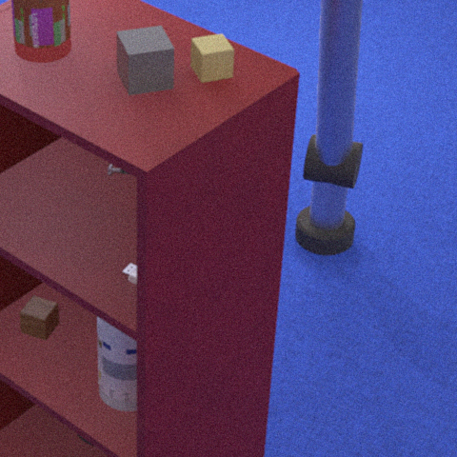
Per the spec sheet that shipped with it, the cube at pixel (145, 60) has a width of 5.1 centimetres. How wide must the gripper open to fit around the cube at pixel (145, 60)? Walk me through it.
True size ≈ 5.1 cm (given)
No estimate is needed, so the answer is 5.1 cm.
